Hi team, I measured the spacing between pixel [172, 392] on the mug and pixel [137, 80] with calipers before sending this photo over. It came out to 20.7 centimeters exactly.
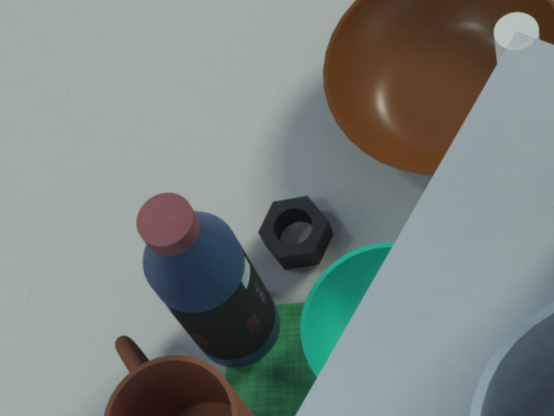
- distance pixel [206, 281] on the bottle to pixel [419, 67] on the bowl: 20.9 centimeters.
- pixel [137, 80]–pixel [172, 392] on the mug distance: 20.7 centimeters.
